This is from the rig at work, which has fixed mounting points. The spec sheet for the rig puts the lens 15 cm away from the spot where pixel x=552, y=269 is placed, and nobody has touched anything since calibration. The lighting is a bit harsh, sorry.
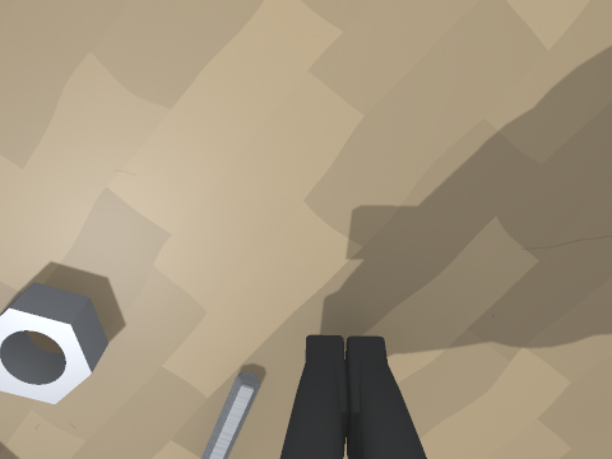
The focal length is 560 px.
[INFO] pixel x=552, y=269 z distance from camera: 15 cm.
